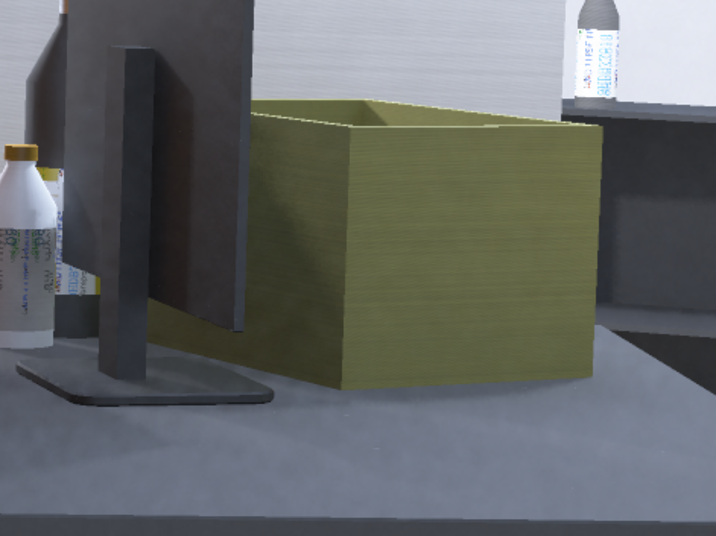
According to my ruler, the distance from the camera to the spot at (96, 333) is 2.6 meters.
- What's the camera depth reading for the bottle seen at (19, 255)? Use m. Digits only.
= 2.51
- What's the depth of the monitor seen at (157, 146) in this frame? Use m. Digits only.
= 2.29
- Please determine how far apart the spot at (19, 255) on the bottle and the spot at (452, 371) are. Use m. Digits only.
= 0.34
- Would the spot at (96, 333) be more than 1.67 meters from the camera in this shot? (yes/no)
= Yes
